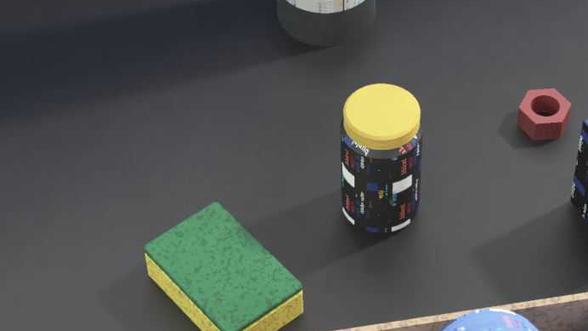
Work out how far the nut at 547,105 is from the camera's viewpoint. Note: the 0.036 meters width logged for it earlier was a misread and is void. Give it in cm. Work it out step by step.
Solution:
Real size ≈ 4.2 cm
Endpoints: (521, 103), (566, 125)
Size in pixels = sqrt((566 - 521)^2 + (125 - 103)^2) = 50 px
Focal length ≈ 1550 px
Depth = focal length * real size / size in pixels = 1550 * 4.2 / 50 = 130.2 cm
